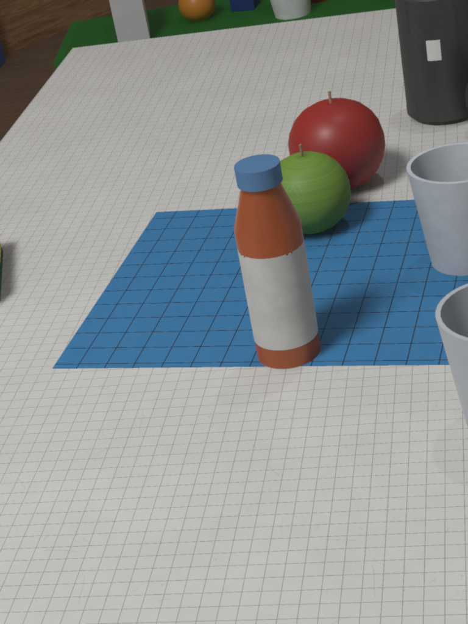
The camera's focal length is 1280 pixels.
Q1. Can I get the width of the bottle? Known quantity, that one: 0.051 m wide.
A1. 0.051 m.

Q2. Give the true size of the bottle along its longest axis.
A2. 0.171 m.

